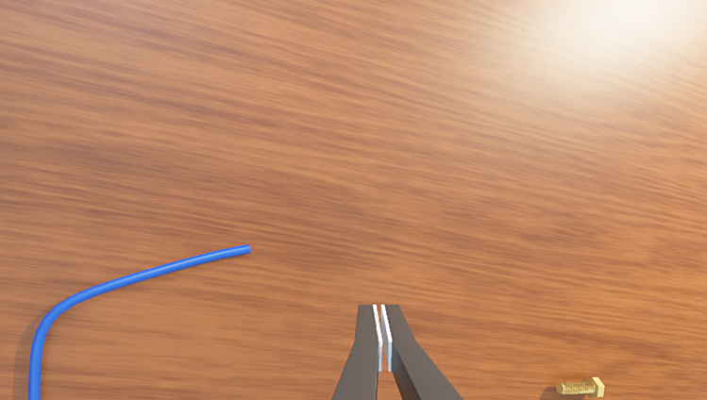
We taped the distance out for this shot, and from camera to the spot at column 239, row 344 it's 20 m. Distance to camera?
About 20.1 cm, going by the photo. Is 20 m a typo?
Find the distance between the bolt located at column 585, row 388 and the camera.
25 cm
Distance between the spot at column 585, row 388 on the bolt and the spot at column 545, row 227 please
8.4 cm
